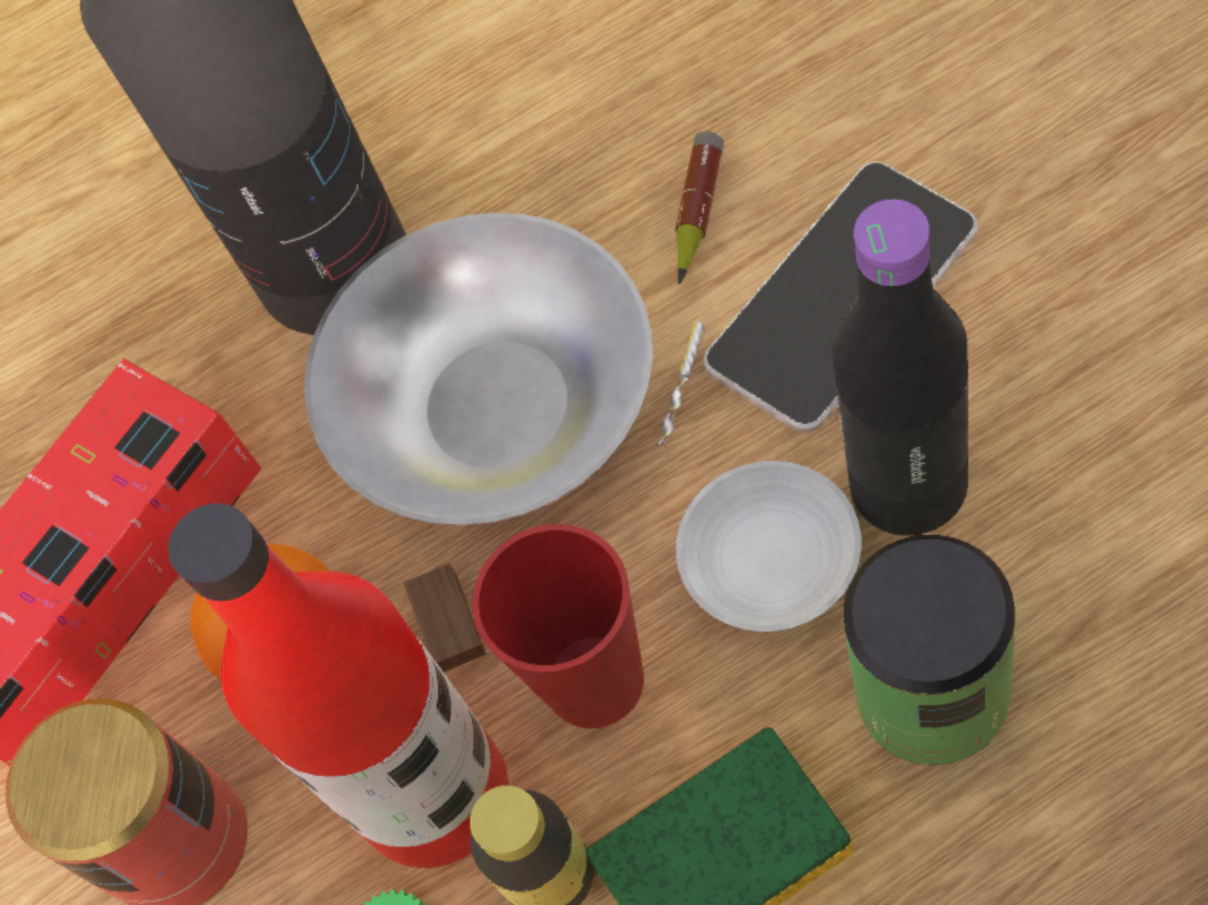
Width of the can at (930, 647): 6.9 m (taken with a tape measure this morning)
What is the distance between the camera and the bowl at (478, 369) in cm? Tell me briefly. About 103 cm from the camera.
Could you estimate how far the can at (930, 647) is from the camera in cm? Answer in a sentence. That's 82.7 cm.
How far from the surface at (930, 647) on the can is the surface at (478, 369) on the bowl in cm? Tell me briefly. Just about 32.9 cm.
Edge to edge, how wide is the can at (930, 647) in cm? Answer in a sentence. That 6.9 m doesn't fit this picture. I'd estimate 6.9 cm.
